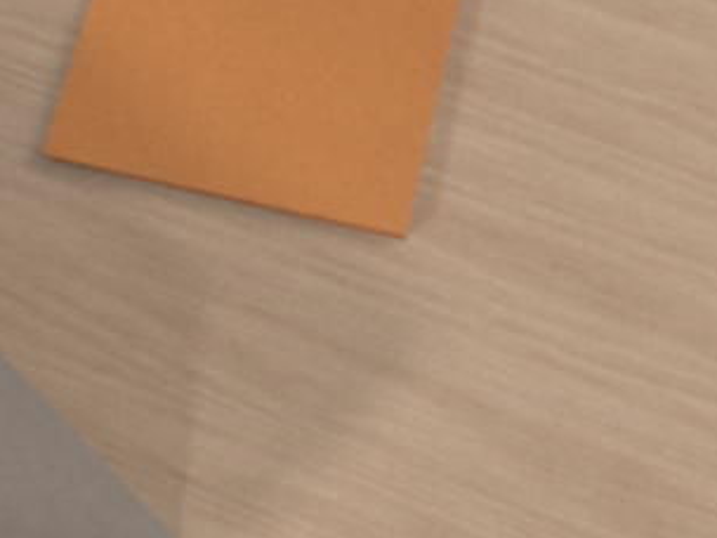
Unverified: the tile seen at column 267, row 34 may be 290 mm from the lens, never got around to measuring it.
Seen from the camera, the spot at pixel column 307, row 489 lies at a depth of 175 mm.
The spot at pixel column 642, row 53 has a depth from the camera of 186 mm.
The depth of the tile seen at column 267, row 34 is 183 mm.
